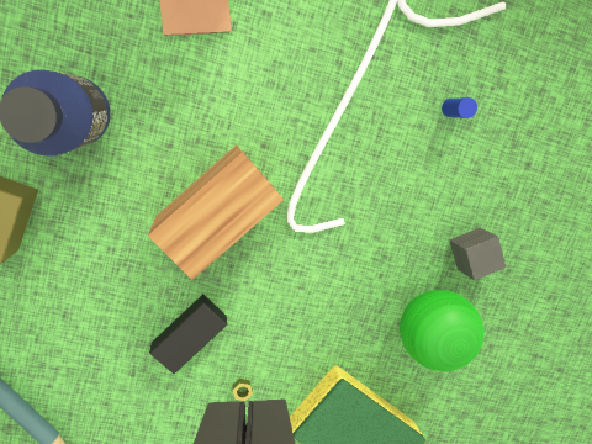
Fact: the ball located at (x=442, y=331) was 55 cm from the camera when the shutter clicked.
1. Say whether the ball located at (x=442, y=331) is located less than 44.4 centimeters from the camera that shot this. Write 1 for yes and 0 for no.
0
